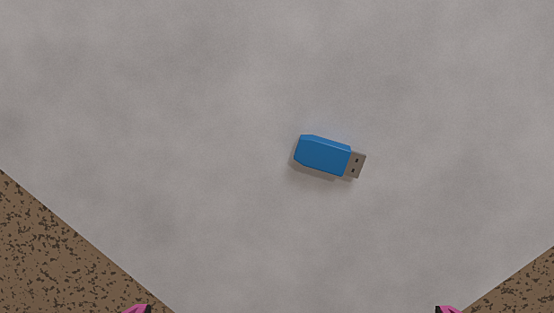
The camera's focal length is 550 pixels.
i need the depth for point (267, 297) Close to 344 mm.
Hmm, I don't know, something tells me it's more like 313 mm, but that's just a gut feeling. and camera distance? I'd say 344 mm.
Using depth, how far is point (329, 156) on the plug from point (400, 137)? I'd say 41 mm.
